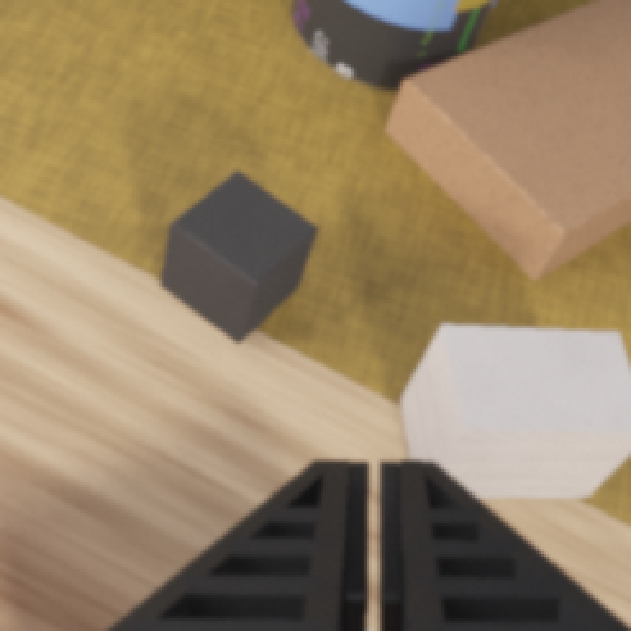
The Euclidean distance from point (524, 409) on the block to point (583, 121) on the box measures 14.4 cm.
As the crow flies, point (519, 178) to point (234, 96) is 10.7 cm.
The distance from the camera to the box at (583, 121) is 37 cm.
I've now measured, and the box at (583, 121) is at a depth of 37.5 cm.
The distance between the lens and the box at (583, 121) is 37.5 cm.
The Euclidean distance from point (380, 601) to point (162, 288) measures 22.9 cm.
